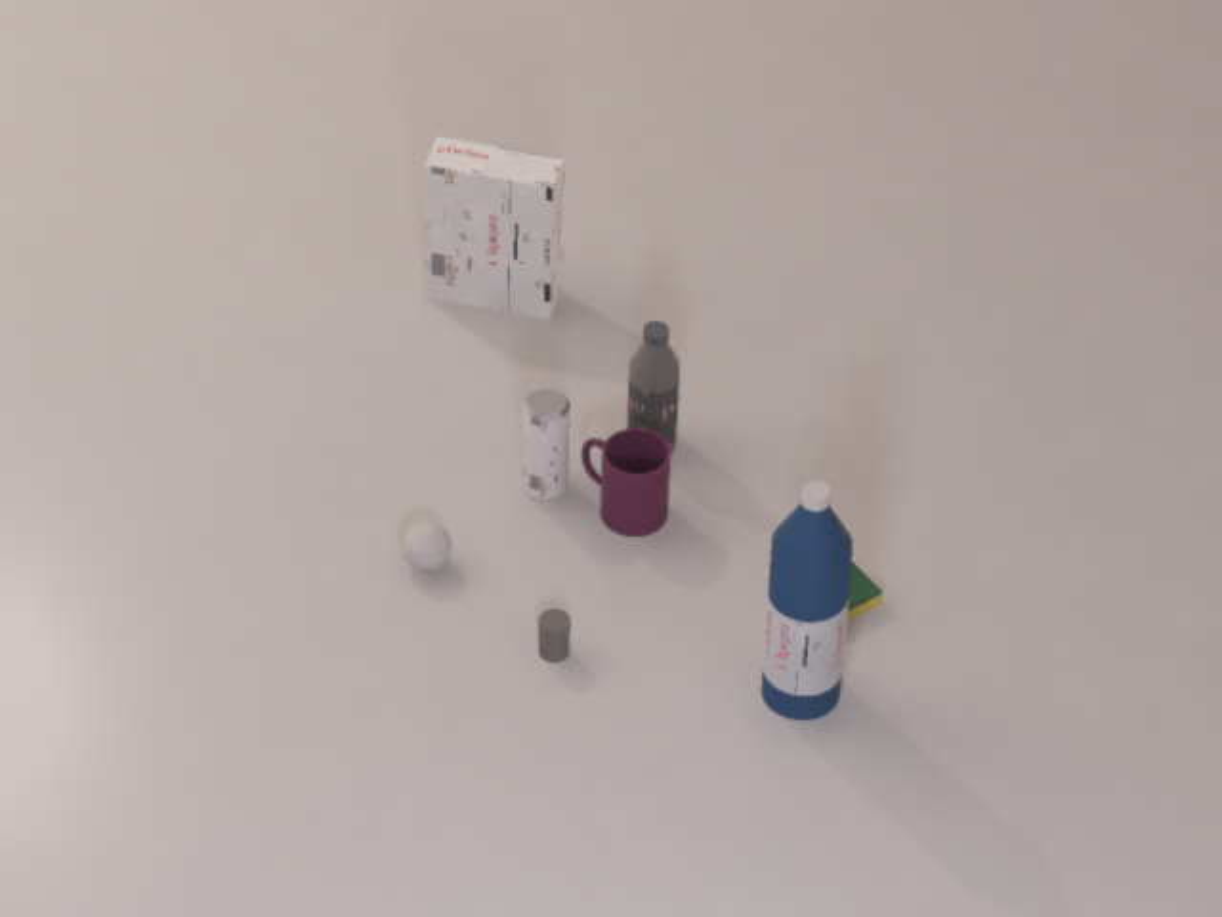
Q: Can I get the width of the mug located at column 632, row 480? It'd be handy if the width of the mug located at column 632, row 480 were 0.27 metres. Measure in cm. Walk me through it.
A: Distance ≈ 532.9 cm
Edge pixels: (596, 482), (669, 482)
Apparent size = 669 − 596 = 73 px
Focal length ≈ 4680 px
Real size = distance × apparent size / focal length = 532.9 × 73 / 4680 = 8.3 cm
